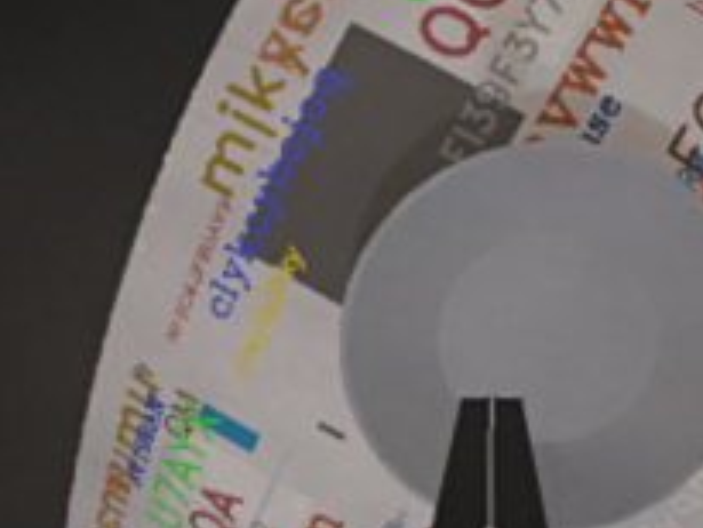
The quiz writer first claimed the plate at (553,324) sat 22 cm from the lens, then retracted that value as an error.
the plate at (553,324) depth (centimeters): 21
